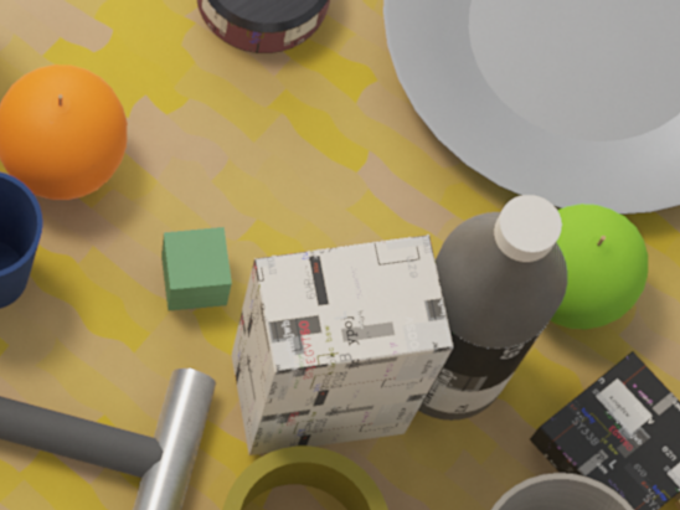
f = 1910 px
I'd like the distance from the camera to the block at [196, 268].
112.2 cm
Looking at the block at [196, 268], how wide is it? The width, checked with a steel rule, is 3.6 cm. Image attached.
3.6 cm
